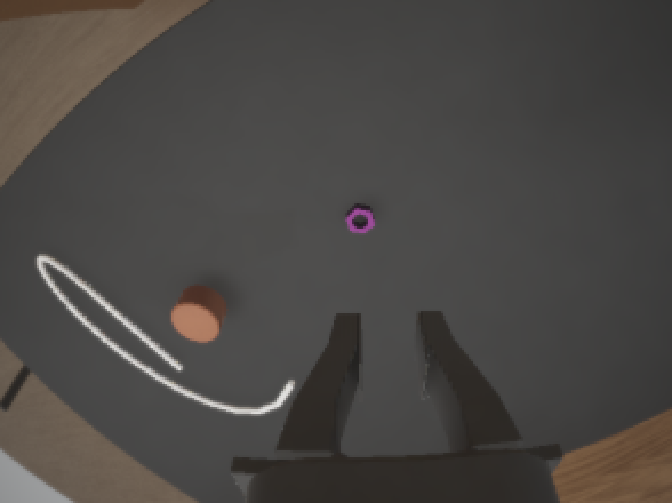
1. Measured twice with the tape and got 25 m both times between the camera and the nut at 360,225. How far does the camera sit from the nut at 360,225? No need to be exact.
About 25 centimeters, going by the photo. Is 25 m a typo?
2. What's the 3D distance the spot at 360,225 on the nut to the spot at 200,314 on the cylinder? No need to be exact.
13 centimeters
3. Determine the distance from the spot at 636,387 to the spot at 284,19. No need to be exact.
49 centimeters
